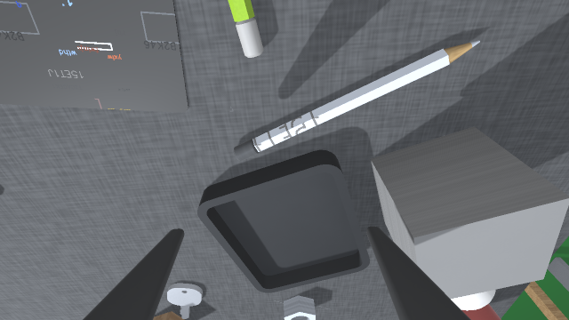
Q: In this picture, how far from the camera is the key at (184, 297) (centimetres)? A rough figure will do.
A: The key at (184, 297) sits about 21 centimetres away.
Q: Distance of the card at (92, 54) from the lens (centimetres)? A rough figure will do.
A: Depth: 11 centimetres.
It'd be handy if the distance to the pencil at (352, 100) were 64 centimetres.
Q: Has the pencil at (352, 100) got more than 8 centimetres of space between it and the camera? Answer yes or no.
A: Yes.
